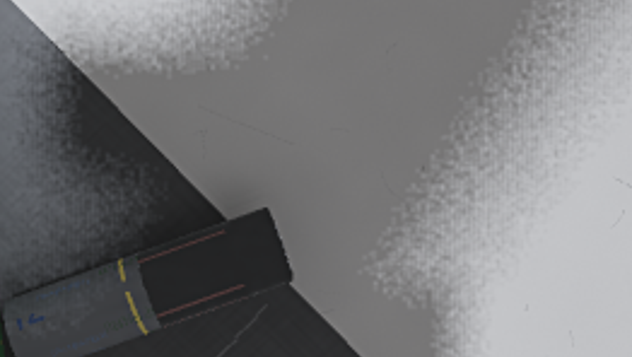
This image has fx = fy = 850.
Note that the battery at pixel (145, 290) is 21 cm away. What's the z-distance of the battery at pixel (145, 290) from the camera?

Depth: 21 cm.

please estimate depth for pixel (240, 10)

Depth: 22.5 cm.

